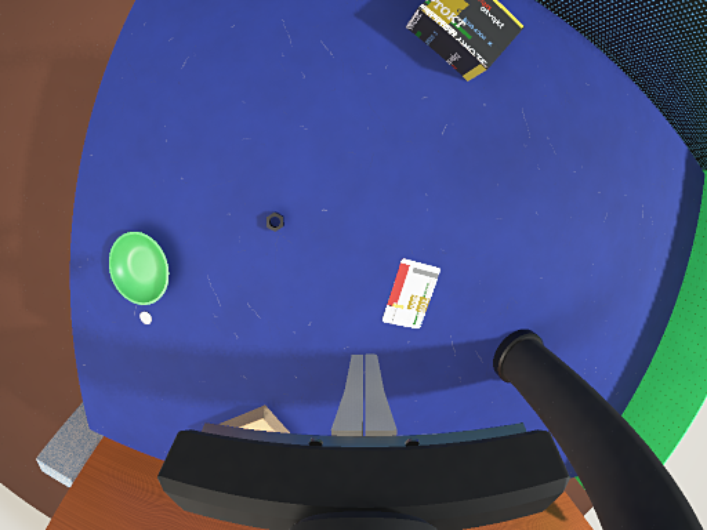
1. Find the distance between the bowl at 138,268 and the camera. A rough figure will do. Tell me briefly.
The depth is 0.34 m.
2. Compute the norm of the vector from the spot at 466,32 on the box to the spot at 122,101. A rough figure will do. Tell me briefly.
Looks like 0.43 m.
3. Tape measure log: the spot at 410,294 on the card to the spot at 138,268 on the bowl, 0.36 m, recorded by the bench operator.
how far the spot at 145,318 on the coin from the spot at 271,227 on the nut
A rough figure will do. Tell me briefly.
0.23 m
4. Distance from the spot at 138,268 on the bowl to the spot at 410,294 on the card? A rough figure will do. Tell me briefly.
The stated value is 0.36 m.
